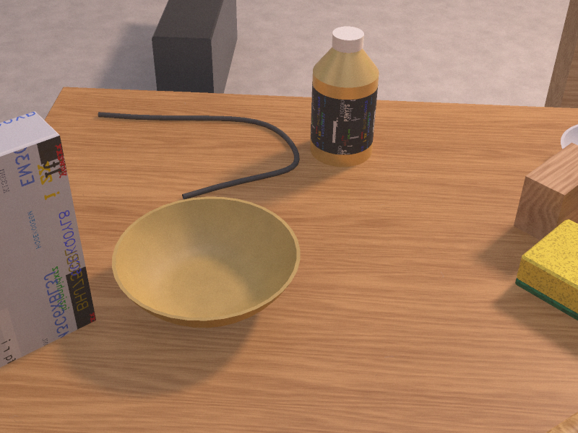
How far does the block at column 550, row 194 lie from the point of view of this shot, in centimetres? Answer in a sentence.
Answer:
The distance between the lens and the block at column 550, row 194 is 70.2 centimetres.
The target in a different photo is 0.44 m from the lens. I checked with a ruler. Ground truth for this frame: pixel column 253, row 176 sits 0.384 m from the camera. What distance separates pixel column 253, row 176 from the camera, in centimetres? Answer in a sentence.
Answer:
Pixel column 253, row 176 has a depth from the camera of 38.4 centimetres.
